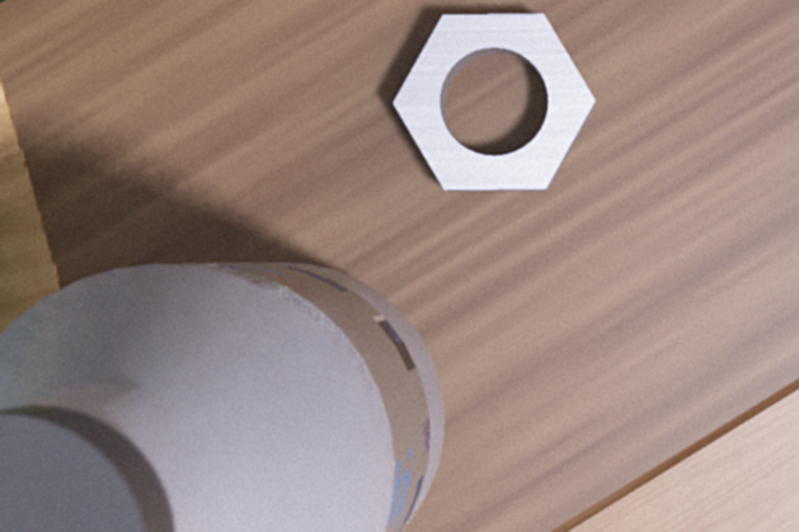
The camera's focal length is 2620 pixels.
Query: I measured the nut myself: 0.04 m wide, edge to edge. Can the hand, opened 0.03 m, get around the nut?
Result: no
